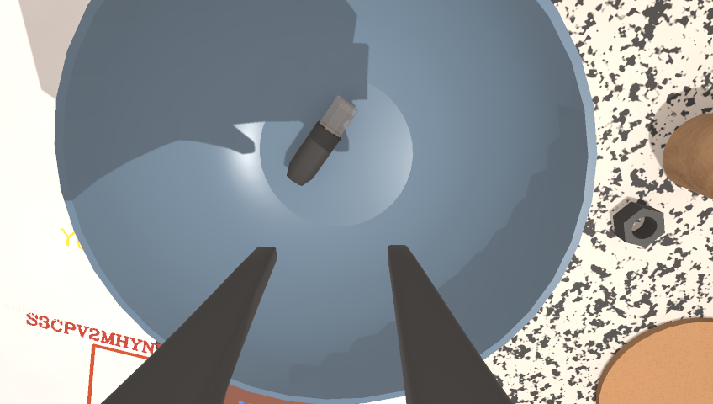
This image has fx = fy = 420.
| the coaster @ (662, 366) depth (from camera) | 25 centimeters. |
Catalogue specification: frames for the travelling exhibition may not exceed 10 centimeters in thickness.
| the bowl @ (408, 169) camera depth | 21 centimeters. |
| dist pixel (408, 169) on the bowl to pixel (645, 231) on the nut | 13 centimeters. |
